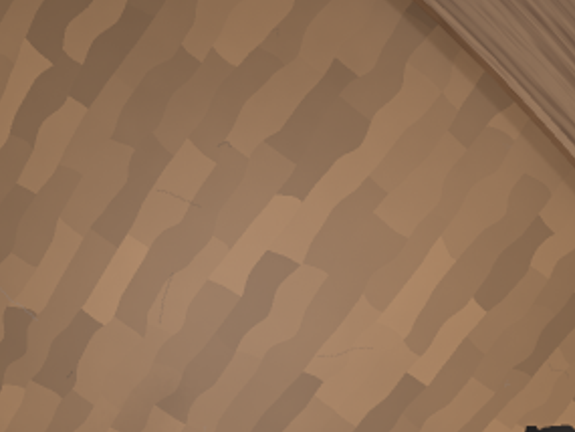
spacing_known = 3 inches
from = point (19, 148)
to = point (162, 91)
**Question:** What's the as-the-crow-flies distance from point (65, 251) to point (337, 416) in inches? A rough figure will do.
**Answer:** 6 inches.

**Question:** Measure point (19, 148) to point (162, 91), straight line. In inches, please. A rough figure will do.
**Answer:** 3 inches.

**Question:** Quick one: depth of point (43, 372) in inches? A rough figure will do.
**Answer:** 13 inches.

